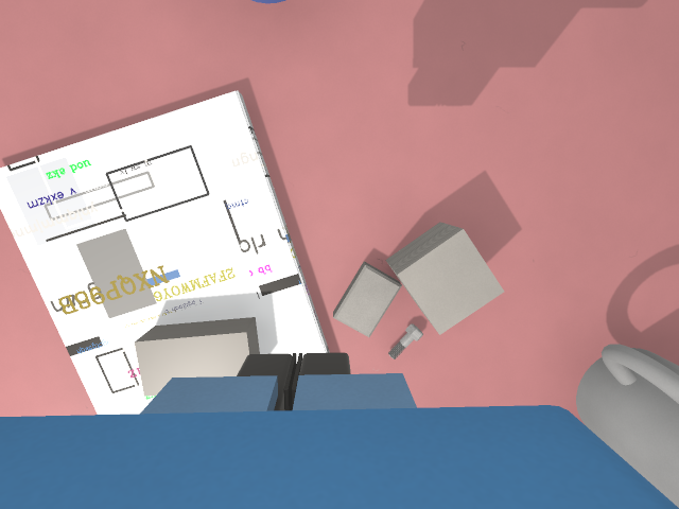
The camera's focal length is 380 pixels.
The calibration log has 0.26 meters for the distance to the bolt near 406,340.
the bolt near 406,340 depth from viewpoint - 0.26 meters
